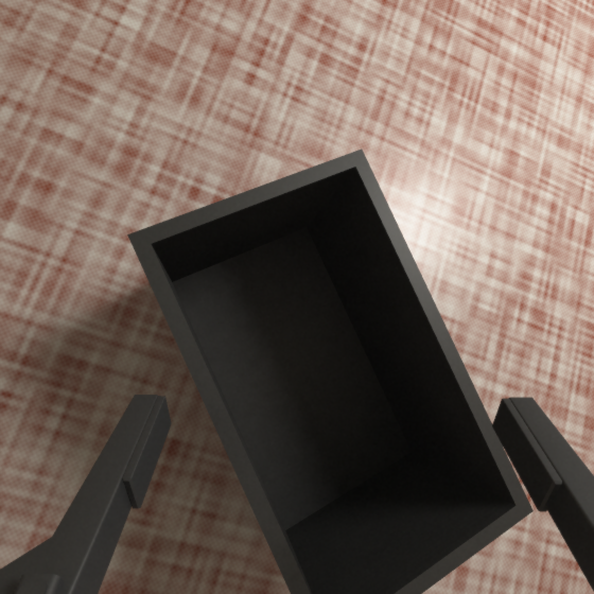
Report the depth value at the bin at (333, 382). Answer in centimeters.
22.5
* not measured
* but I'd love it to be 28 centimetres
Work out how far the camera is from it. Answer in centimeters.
22.5
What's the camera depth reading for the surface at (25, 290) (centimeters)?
19.9
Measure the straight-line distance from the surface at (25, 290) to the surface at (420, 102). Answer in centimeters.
26.5
